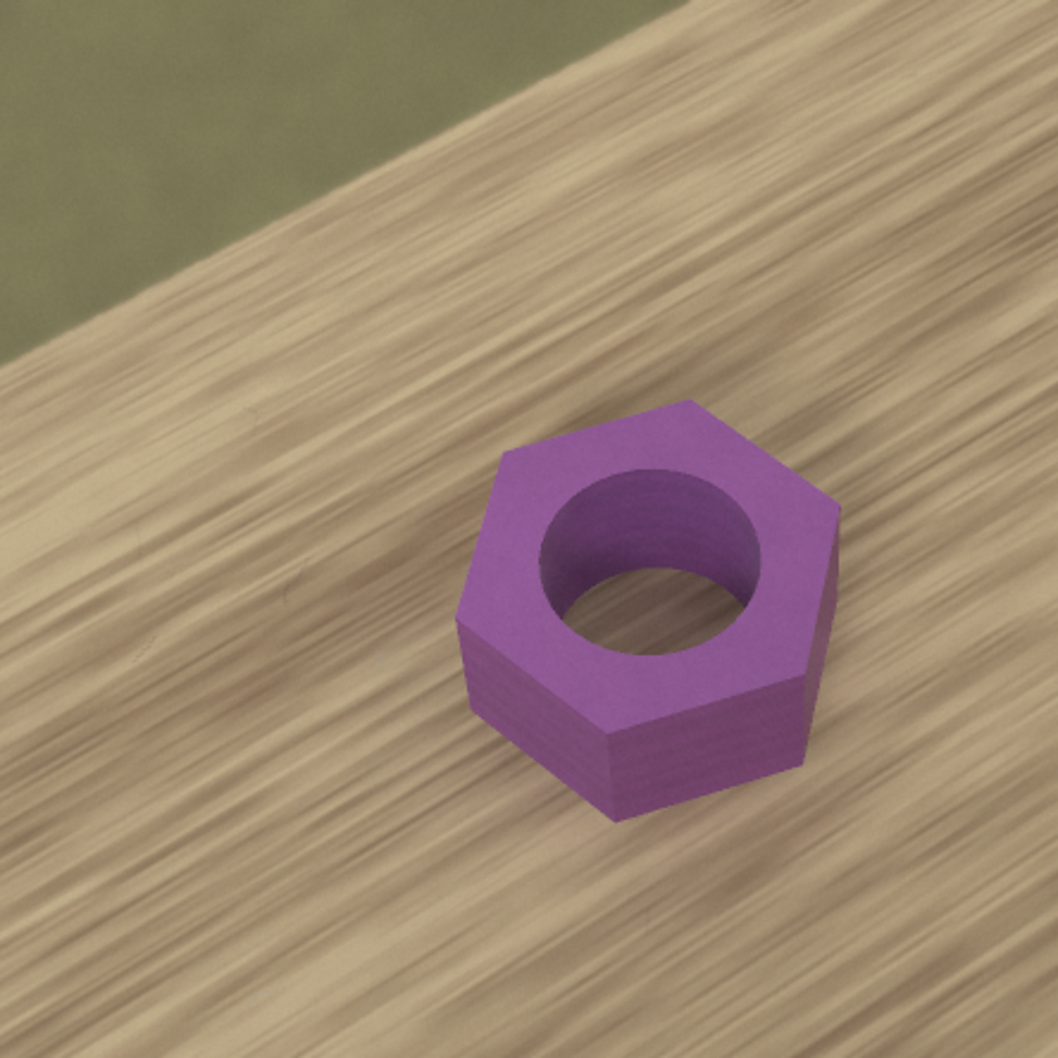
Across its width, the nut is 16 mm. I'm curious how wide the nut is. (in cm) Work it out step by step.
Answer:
Real size ~ 1.6 cm, as given
So the width is 1.6 cm.
